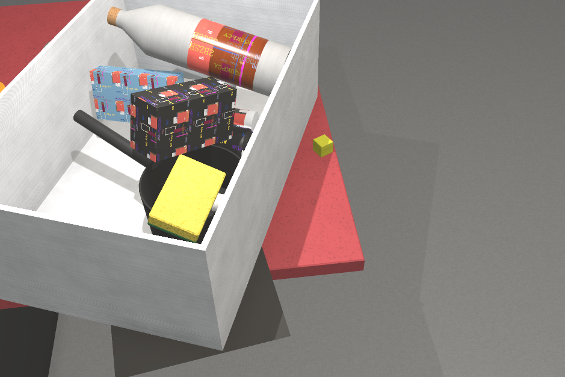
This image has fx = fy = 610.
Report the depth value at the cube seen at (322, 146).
110.1 cm.
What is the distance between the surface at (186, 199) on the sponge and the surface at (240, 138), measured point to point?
23.4 cm.
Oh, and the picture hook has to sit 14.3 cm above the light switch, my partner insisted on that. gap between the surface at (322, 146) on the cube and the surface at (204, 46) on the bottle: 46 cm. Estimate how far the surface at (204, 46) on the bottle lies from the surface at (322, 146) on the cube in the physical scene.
46 cm.
